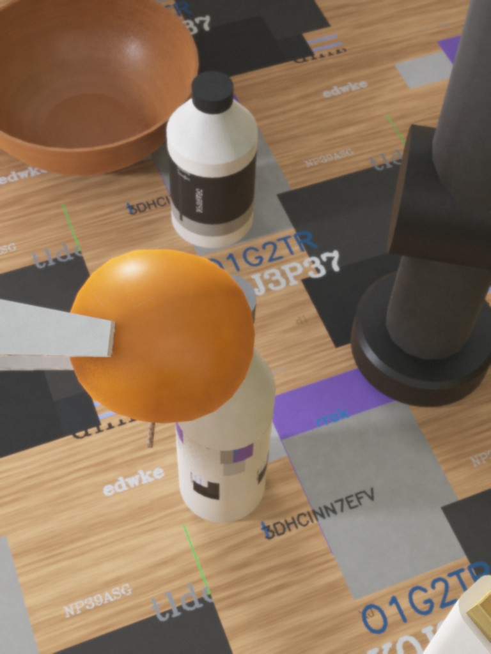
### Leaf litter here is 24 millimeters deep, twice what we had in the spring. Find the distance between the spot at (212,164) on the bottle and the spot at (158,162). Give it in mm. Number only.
144

